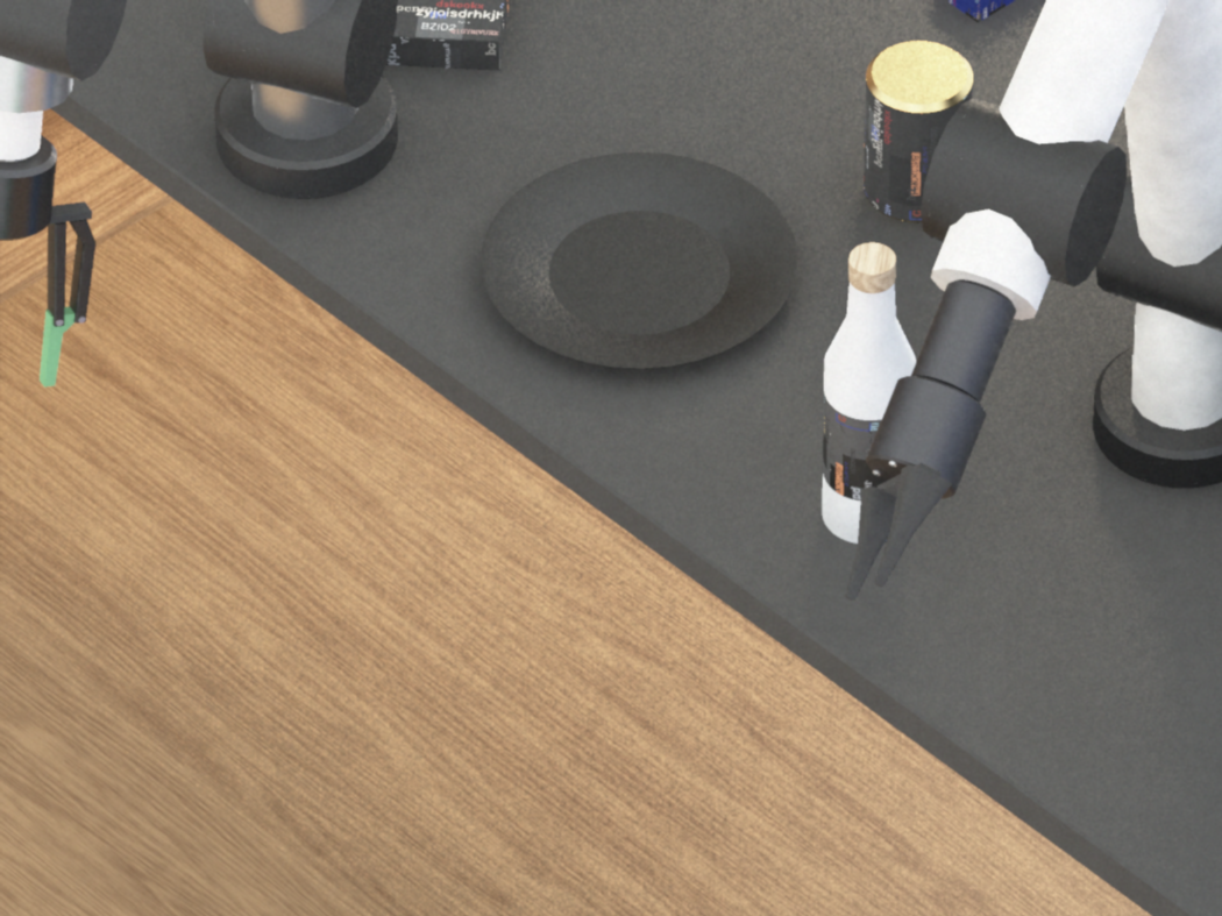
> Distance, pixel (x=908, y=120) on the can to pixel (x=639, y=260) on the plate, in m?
0.21 m
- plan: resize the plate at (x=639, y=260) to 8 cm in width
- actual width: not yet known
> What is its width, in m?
0.22 m
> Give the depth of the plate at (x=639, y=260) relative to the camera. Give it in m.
4.82 m
